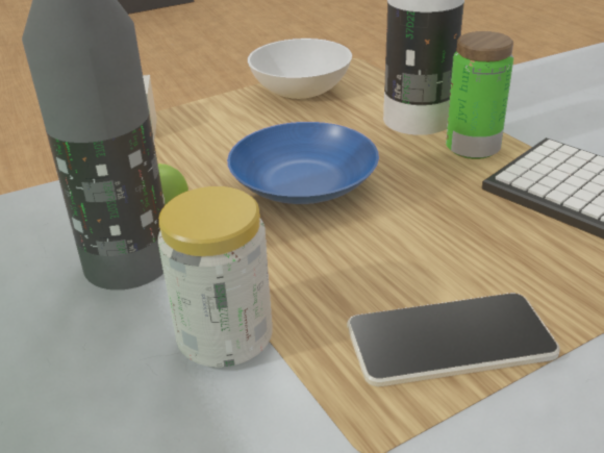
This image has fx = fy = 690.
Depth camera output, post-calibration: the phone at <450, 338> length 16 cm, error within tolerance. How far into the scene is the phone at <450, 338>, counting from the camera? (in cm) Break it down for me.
Actual span = 16.0 cm (from the question)
Edges: (355, 352), (544, 324)
Span in pixels = sqrt((544 - 355)**2 + (352 - 324)**2) = 191 px
Depth = focal length * actual span / span in pixels = 690 * 16.0 / 191 = 57.8 cm
